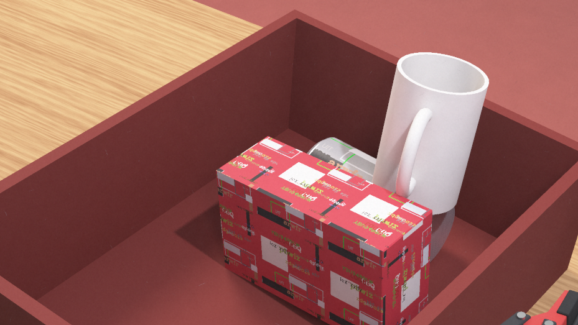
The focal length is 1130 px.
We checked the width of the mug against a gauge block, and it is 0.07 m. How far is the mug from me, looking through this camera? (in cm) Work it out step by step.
Actual size = 7.0 cm (your figure)
Edges: (385, 120), (472, 143)
Size in the image = √((472 − 385)² + (143 − 120)²) = 90 px
Distance from the camera = focal length × actual size / size in the image = 1130 × 7.0 / 90 = 87.9 cm
